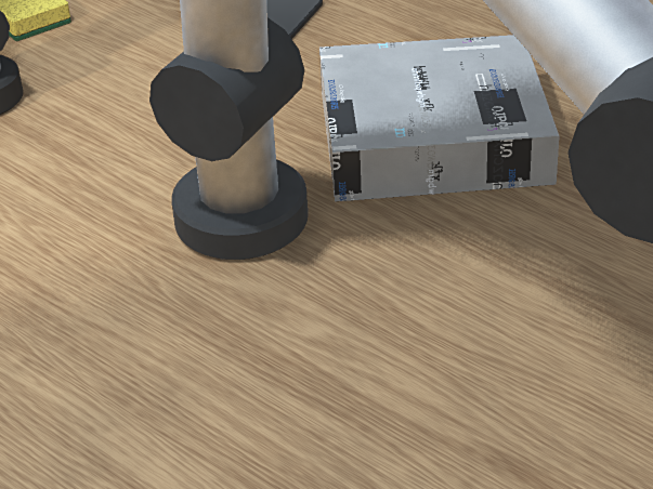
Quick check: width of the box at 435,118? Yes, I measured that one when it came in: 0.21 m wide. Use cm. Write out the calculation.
Physical size ~ 21.0 cm (given)
Answer: 21.0 cm
